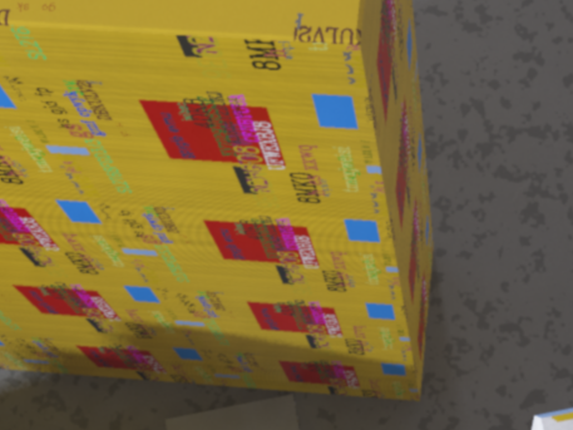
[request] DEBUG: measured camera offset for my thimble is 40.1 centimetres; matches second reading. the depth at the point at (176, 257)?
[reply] about 39.6 centimetres
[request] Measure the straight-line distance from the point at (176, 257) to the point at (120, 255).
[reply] about 1.6 centimetres
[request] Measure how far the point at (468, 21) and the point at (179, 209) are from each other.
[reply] about 26 centimetres
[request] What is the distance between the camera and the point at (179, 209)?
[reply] about 35.8 centimetres
